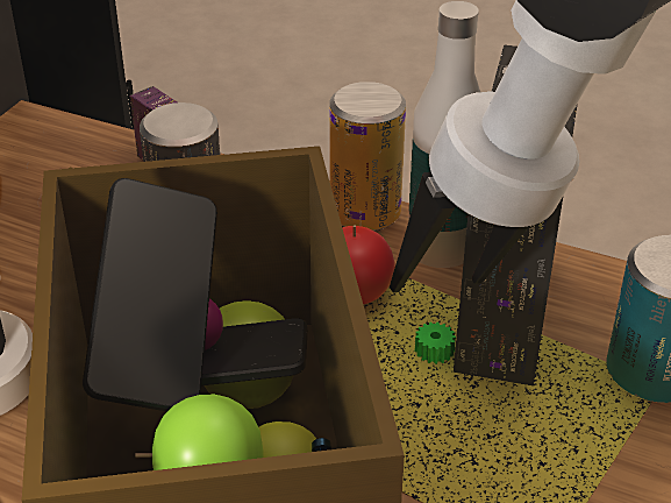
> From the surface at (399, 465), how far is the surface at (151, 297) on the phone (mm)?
217 mm
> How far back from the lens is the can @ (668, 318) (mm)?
813 mm
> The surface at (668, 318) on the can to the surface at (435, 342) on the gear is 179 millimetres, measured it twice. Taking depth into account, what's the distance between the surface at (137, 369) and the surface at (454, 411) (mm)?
263 mm
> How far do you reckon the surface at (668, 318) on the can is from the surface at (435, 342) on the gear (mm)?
179 mm
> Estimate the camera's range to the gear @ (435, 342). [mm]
895 mm
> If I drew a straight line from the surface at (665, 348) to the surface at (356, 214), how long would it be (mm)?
308 mm
